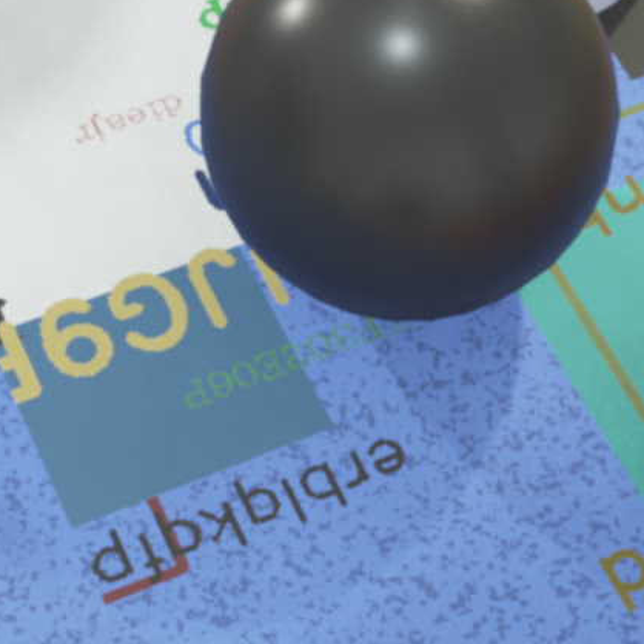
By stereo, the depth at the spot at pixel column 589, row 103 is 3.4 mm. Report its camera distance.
3.4 mm can't be right. It looks like about 356 mm.
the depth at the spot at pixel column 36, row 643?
361 mm
